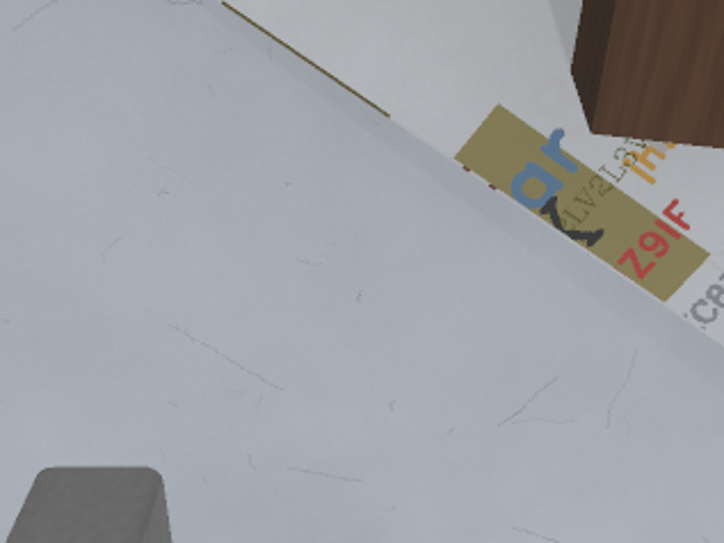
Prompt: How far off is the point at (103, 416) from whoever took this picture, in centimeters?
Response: 26.8cm

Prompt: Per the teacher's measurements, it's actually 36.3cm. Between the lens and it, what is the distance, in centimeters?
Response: 36.3cm

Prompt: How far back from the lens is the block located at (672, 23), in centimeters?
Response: 23.4cm

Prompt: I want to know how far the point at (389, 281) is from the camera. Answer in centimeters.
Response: 33.6cm

